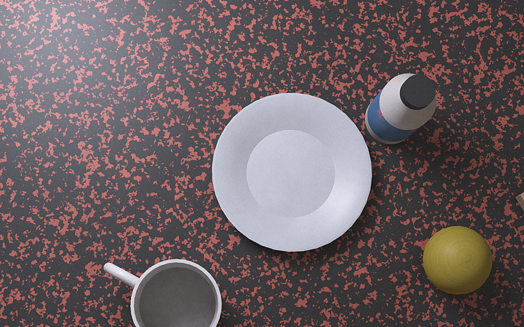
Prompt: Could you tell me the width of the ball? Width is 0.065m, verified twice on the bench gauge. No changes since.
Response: 0.065m

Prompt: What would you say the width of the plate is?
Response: 0.158m

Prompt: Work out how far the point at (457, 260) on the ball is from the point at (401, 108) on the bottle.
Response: 0.155m

